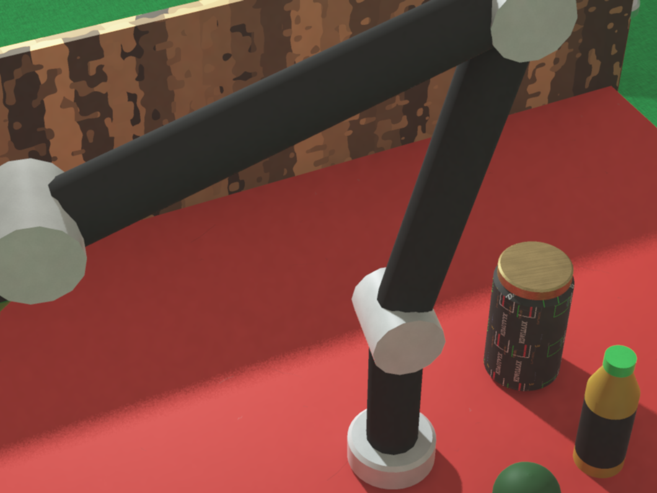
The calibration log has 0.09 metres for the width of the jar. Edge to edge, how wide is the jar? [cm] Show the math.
True size ≈ 9.0 cm (given)
So the width is 9.0 cm.
